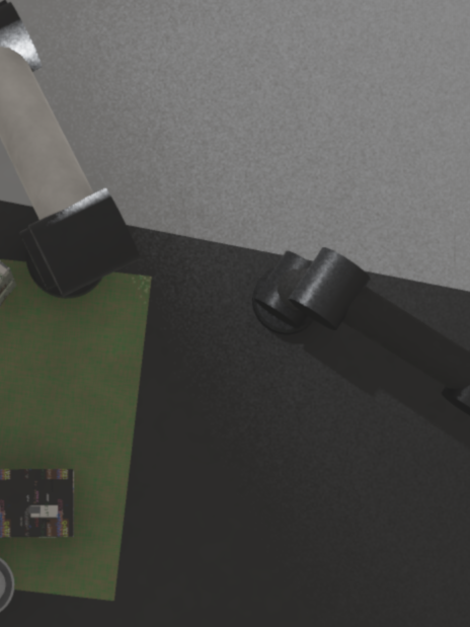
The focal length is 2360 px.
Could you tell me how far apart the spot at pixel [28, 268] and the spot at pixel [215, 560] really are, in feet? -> Approximately 1.5 ft
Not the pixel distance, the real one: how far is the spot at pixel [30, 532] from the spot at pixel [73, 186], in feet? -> Approximately 2.4 ft
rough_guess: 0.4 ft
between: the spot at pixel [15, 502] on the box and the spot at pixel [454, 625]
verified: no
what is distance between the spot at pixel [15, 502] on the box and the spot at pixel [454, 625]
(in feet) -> Approximately 2 ft
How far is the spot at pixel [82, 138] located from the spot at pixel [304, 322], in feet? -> Approximately 3.2 ft
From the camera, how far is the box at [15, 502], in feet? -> Approximately 10.2 ft
